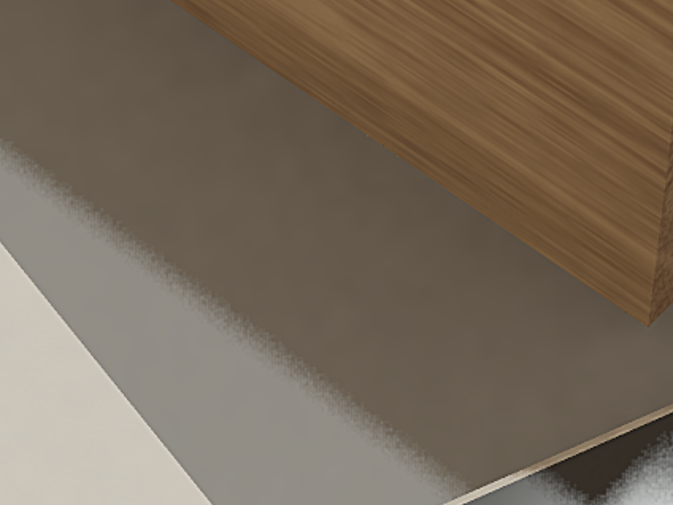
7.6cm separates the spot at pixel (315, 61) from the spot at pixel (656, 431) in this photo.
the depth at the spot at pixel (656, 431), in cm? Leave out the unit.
30.7

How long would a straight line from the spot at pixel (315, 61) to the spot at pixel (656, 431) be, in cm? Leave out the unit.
7.6

